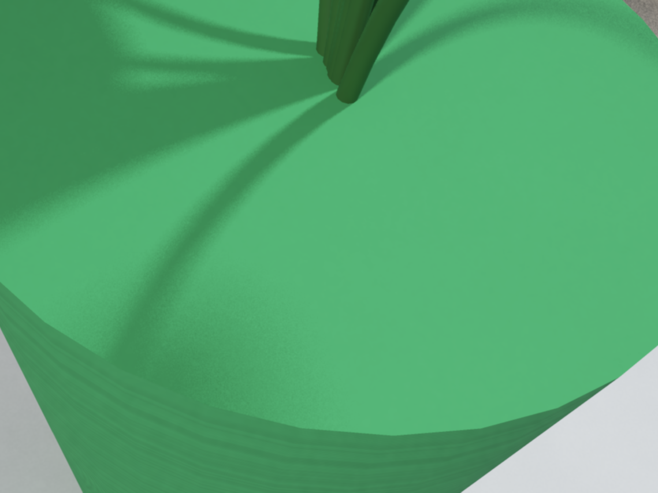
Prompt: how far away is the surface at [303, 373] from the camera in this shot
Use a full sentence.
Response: In camera coordinates, the surface at [303, 373] has a depth of 130 mm.

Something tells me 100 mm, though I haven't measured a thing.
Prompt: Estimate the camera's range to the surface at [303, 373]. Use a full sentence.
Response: The depth at the surface at [303, 373] is 130 mm.

